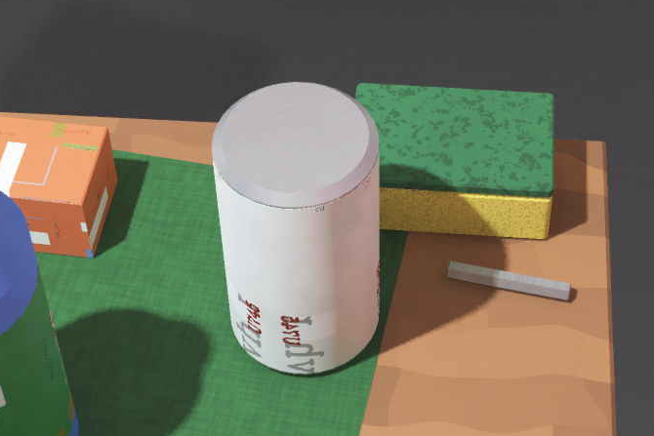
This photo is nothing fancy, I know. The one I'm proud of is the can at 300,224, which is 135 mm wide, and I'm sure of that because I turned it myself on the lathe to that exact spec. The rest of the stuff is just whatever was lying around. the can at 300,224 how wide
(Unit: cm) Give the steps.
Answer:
Physical span ~ 13.5 cm (your figure)
There's nothing to calculate: the width is 13.5 cm.
